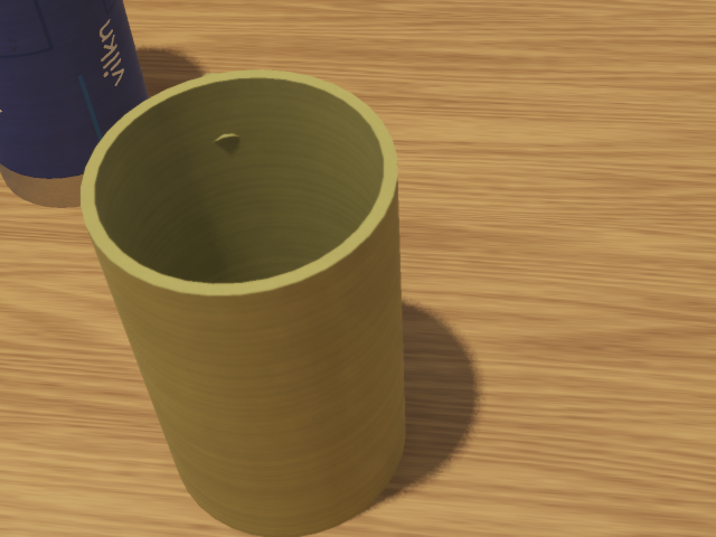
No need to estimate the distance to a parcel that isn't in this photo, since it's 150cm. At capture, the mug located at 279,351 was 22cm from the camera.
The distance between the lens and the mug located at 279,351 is 22cm.
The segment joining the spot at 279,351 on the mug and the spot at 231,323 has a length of 1.4cm.
